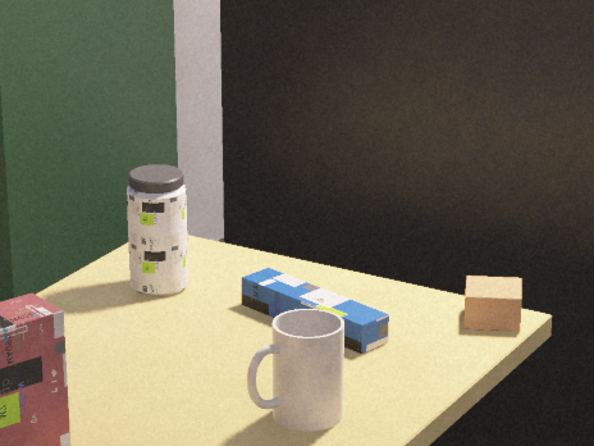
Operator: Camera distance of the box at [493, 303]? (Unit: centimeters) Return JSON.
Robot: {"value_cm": 224}
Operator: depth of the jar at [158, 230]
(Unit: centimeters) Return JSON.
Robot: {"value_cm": 231}
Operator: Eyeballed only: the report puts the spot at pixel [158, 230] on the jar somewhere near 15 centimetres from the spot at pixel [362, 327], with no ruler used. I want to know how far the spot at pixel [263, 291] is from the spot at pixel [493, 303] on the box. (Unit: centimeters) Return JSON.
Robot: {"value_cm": 27}
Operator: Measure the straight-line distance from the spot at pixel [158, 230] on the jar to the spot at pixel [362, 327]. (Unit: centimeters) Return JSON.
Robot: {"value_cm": 29}
